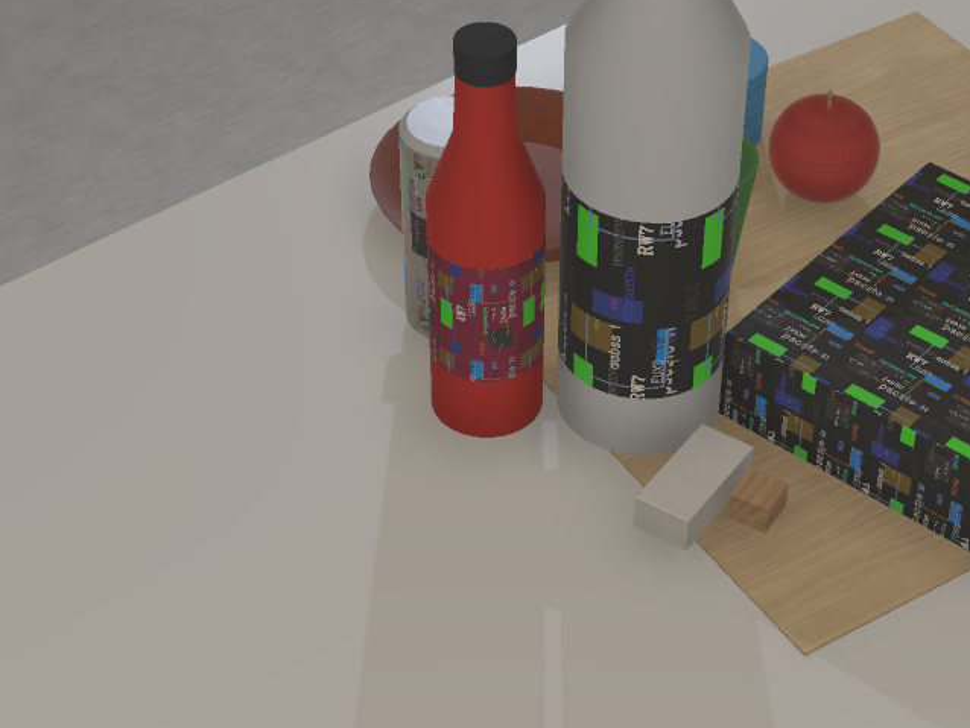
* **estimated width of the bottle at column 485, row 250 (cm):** 6
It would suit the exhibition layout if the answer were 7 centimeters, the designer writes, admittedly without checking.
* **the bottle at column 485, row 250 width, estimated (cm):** 6
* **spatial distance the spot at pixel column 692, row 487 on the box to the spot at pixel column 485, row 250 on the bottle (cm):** 16
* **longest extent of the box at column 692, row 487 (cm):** 7
